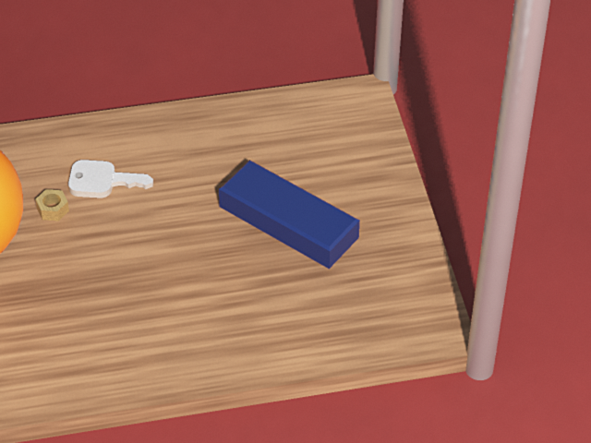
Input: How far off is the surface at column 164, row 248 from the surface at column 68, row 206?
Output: 2 inches
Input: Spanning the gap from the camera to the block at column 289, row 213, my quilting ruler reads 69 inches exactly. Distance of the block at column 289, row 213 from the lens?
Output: 69 inches
